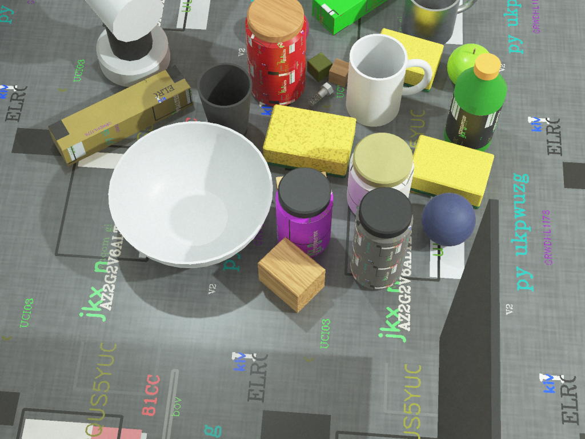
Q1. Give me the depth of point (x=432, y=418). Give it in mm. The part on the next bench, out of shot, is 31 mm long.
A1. 1121 mm

